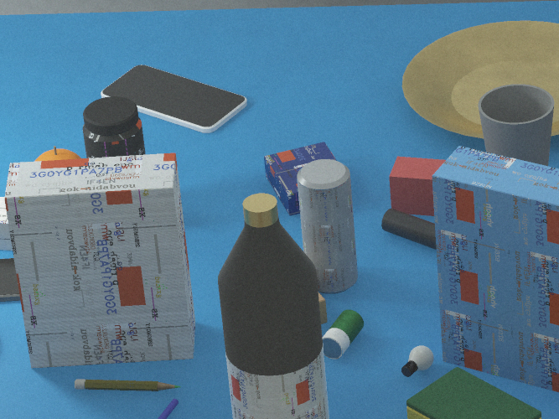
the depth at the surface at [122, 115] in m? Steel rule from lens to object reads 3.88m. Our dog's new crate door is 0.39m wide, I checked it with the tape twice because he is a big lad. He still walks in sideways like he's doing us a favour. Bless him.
3.88m
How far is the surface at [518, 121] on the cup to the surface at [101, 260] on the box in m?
0.66m
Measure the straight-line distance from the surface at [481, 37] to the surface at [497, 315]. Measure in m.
0.8m
